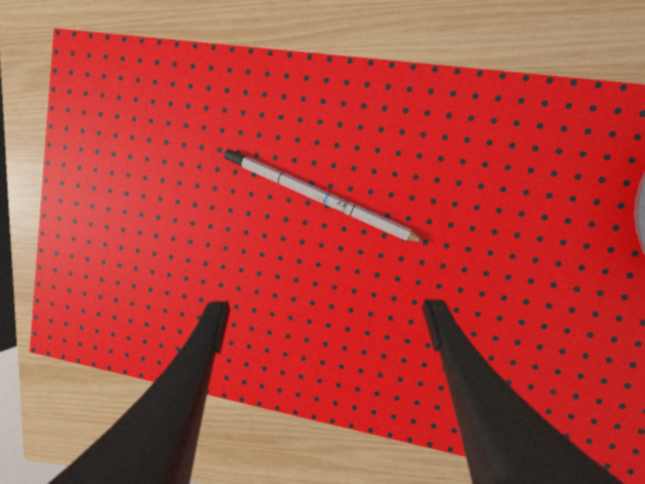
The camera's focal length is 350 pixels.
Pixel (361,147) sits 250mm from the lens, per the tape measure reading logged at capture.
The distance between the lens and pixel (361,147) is 250mm.
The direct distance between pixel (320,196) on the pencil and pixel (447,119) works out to 102mm.
